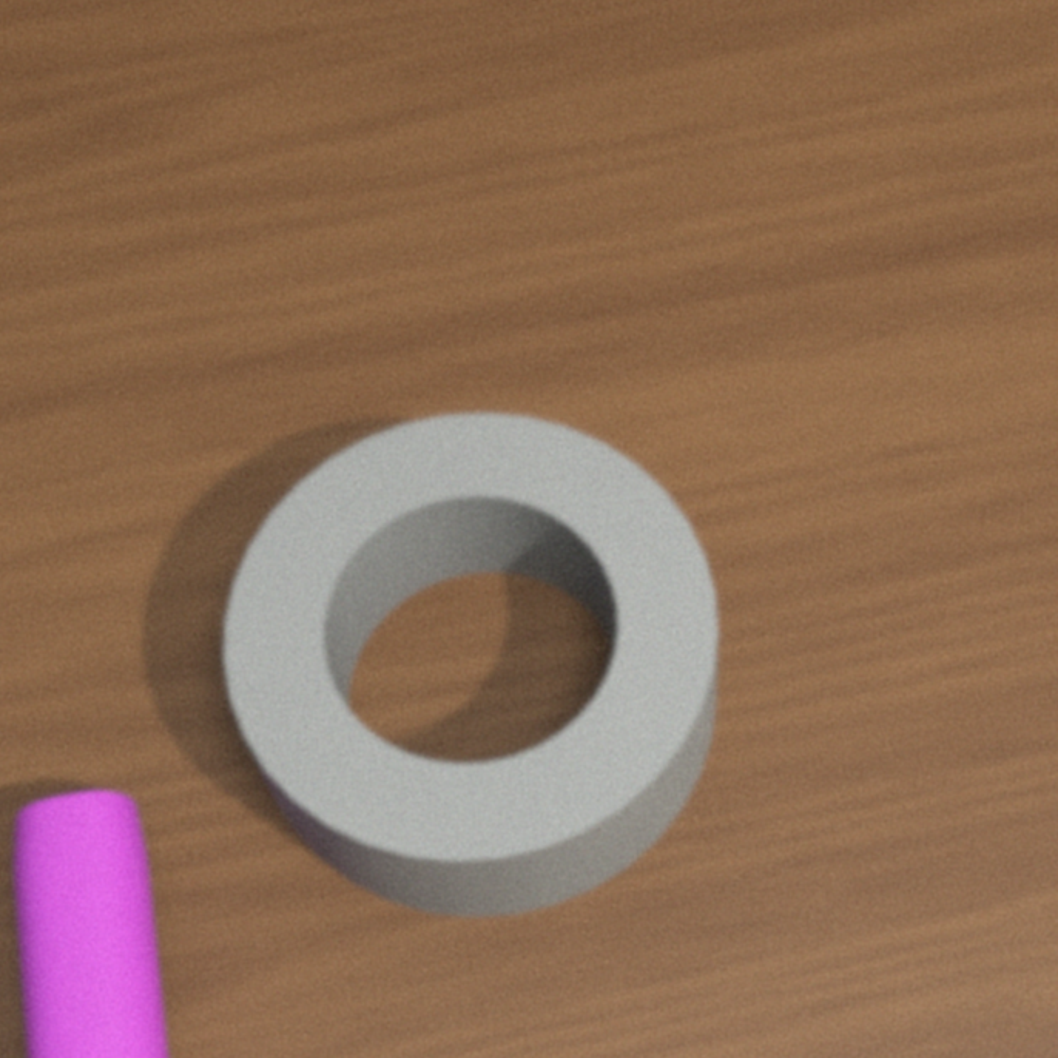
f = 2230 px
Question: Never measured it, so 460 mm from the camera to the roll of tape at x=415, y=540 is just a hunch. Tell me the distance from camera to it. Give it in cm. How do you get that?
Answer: Real size ≈ 5.3 cm
Opposite edges: (225, 665), (716, 665)
Apparent size = 716 - 225 = 491 px
Distance from the camera = focal length × real size / apparent size = 2230 × 5.3 / 491 = 24.1 cm
